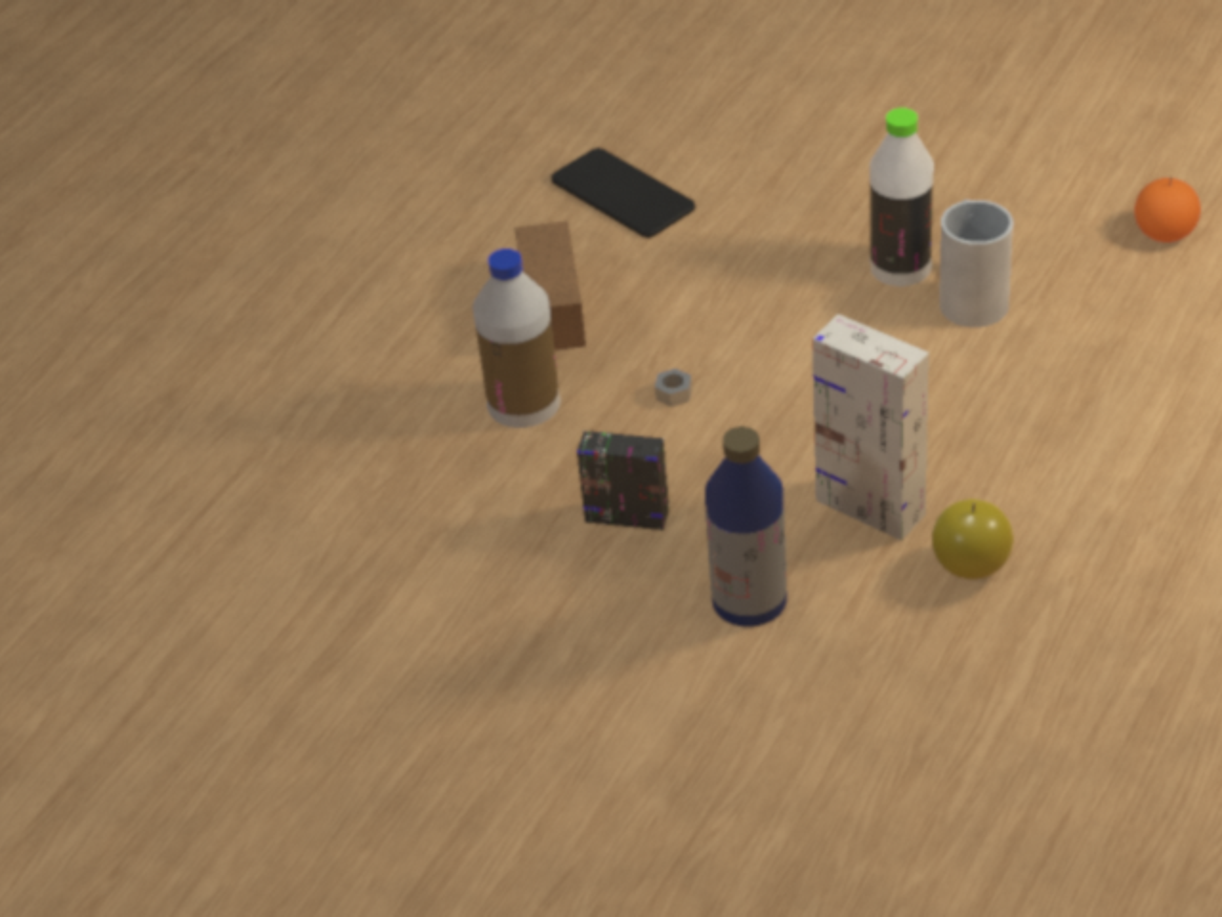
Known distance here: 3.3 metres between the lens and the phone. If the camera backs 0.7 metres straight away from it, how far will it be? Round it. 4 metres
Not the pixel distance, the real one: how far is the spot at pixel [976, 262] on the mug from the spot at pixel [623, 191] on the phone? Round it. ~0.5 metres
